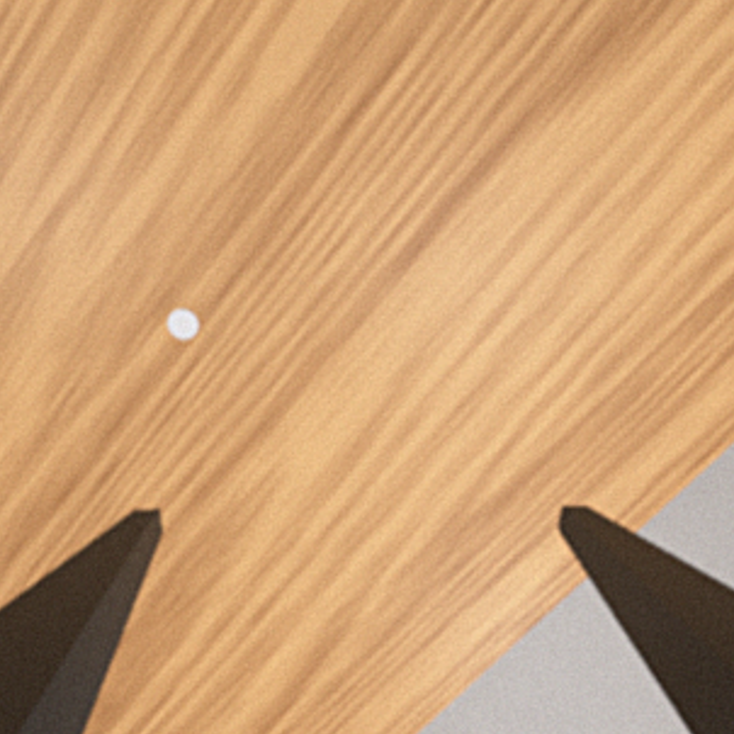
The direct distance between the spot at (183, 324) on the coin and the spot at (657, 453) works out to 360 mm.
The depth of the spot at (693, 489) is 1322 mm.
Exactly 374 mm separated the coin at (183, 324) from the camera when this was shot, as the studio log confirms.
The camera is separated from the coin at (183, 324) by 374 mm.
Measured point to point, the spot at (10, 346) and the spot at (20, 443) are 68 mm apart.
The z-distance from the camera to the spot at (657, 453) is 448 mm.
